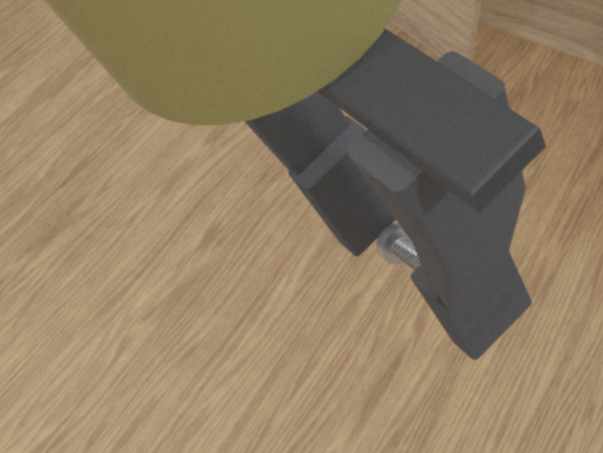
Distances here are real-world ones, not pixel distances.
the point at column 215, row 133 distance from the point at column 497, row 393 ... 68 centimeters
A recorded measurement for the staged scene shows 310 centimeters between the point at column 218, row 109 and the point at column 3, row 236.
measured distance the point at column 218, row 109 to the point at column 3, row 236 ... 310 centimeters
